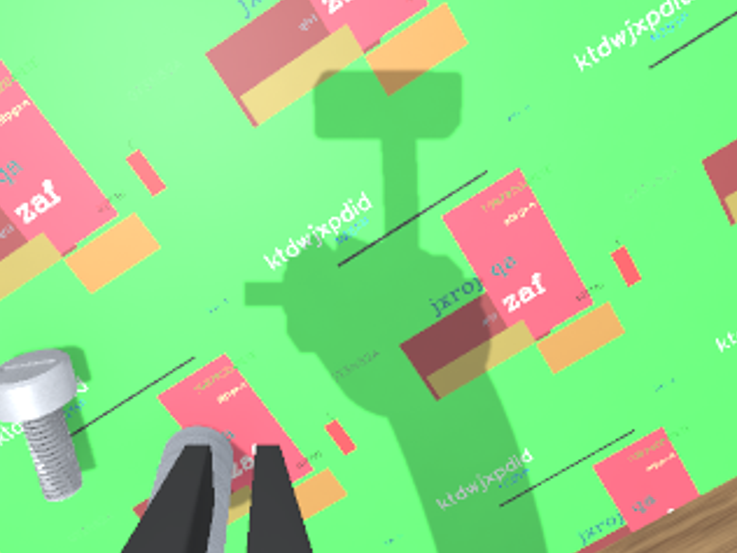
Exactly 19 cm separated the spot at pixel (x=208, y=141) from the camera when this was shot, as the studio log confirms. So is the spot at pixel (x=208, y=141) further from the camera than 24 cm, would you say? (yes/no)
no
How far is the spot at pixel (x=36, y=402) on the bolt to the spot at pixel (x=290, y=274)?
9.7 cm
